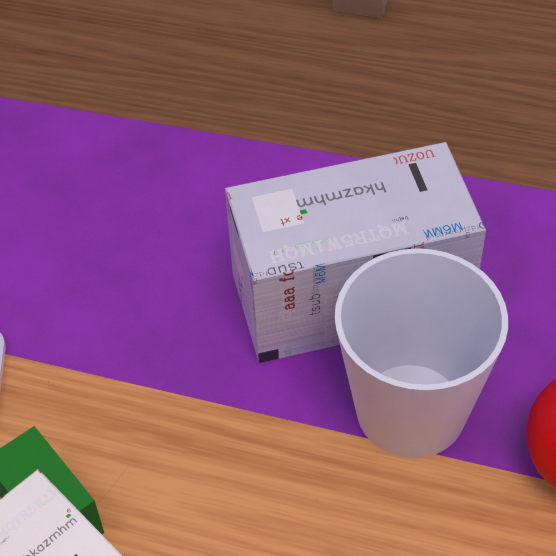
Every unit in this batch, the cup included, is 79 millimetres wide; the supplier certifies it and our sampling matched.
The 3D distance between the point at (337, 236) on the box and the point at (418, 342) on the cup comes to 76 millimetres.
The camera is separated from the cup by 695 millimetres.
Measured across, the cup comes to 79 millimetres.
